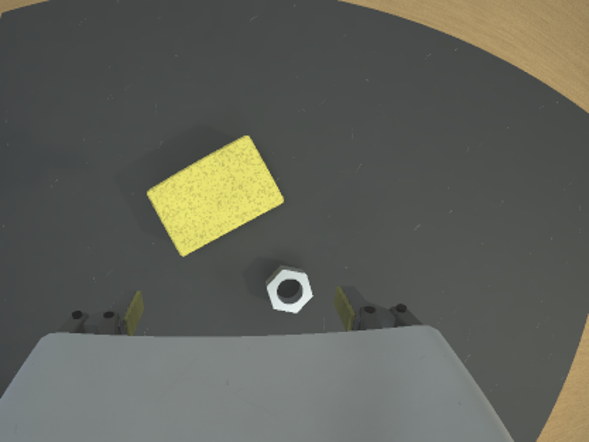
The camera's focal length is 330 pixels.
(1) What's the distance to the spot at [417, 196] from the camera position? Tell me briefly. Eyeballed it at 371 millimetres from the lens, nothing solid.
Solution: Somewhere near 333 millimetres.
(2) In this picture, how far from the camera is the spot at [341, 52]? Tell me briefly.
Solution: Somewhere near 314 millimetres.
